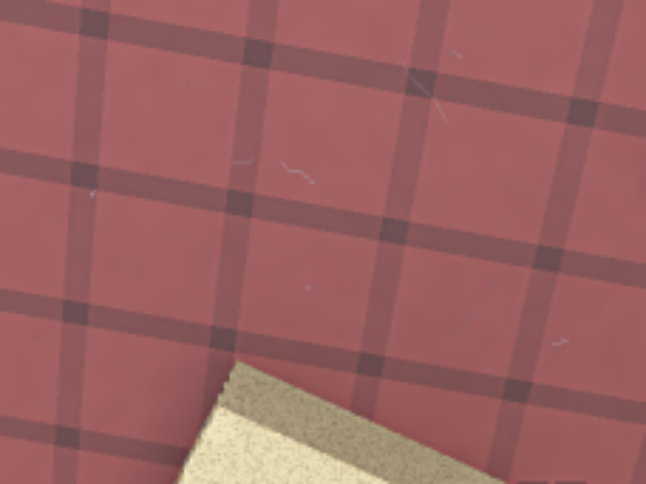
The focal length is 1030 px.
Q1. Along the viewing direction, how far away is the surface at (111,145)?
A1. roughly 30 cm

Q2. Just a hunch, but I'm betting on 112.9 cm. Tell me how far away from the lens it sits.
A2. roughly 30 cm

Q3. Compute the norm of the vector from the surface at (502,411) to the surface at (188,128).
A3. roughly 12.8 cm

